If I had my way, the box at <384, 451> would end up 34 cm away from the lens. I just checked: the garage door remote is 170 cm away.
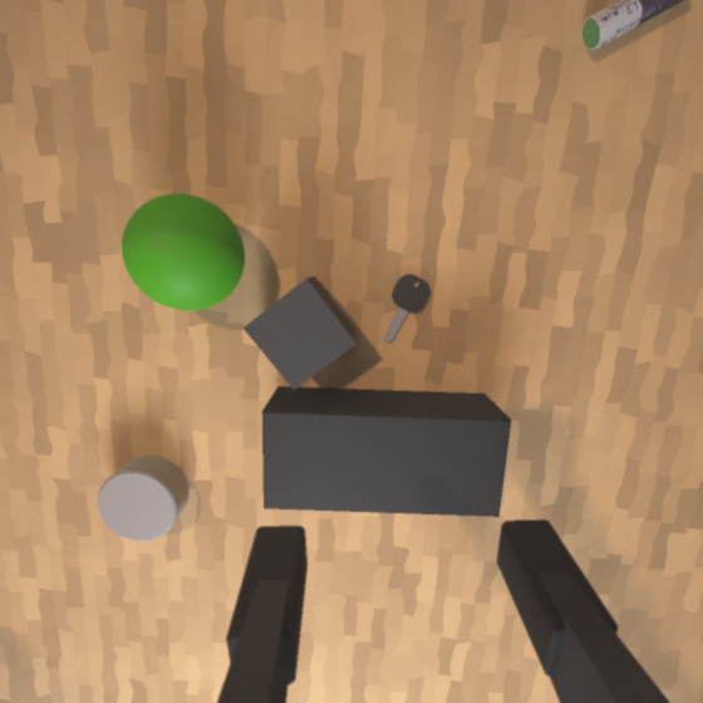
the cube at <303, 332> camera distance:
20 cm
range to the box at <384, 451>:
20 cm
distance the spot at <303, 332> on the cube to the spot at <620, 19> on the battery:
21 cm
